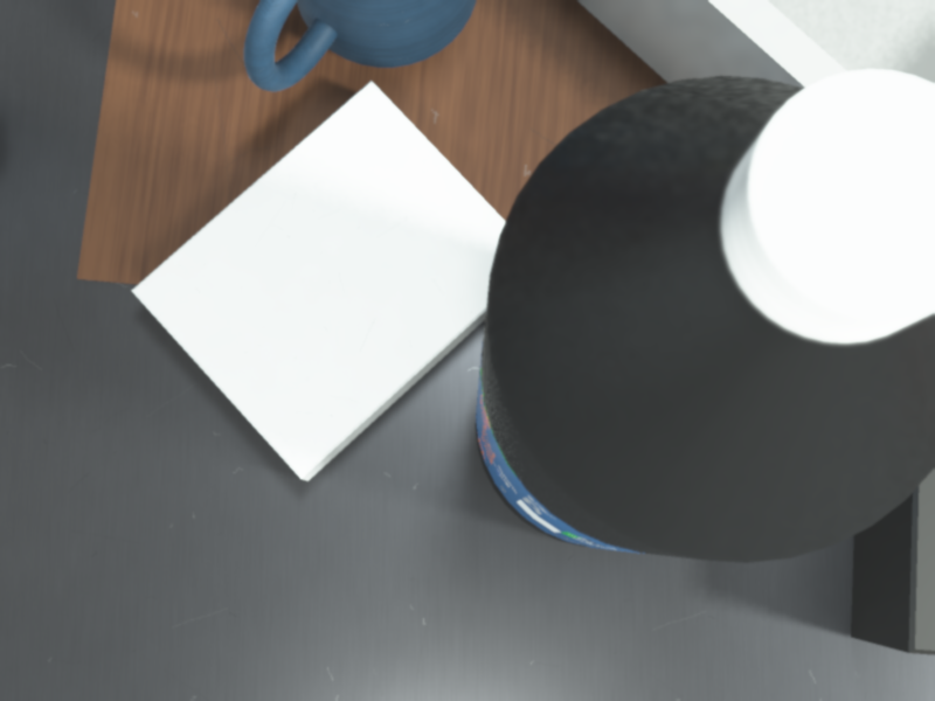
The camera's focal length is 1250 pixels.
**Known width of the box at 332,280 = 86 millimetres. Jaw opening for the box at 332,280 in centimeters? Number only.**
8.6

